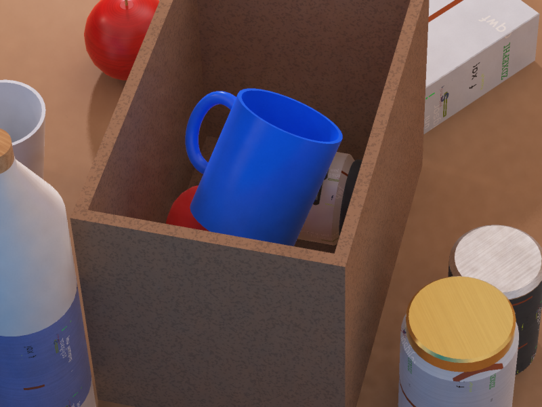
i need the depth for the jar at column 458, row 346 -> 1.5 metres
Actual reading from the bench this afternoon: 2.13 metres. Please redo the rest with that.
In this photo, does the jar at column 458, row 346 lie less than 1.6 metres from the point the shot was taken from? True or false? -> False
